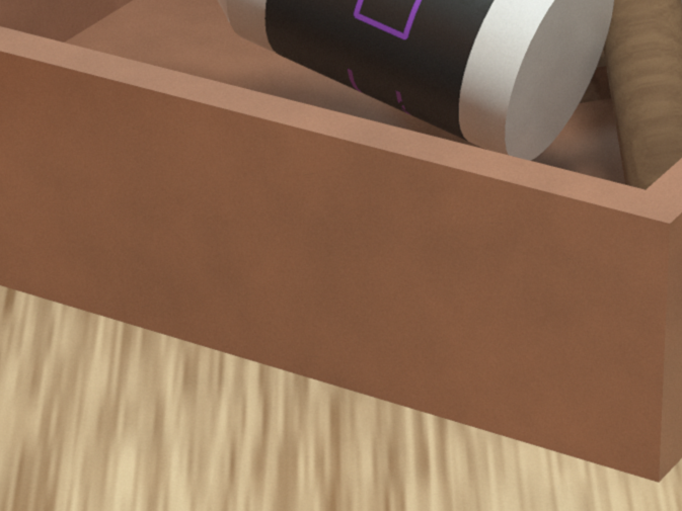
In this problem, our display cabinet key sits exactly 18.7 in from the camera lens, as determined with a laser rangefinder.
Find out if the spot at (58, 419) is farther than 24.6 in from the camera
yes

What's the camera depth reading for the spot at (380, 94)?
35.1 in

